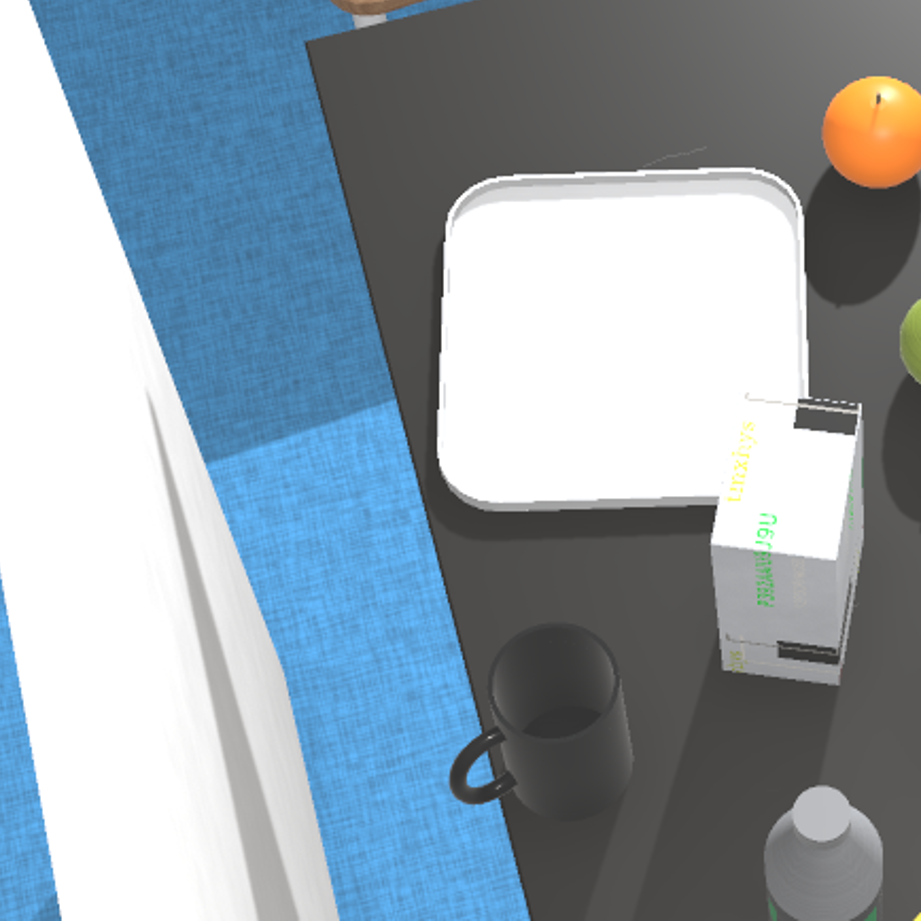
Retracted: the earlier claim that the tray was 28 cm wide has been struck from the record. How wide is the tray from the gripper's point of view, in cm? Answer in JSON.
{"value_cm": 23}
